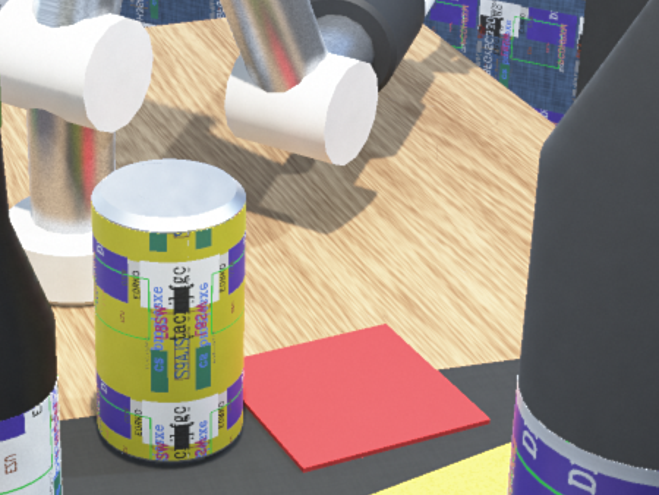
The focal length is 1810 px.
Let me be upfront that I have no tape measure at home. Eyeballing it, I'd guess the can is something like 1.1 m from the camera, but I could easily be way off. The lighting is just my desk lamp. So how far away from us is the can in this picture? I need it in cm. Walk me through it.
Real size ≈ 6.4 cm
Opposite edges: (94, 311), (243, 311)
Size in pixels = 243 − 94 = 149 px
Distance from the camera = focal length × real size / size in pixels = 1810 × 6.4 / 149 = 77.7 cm
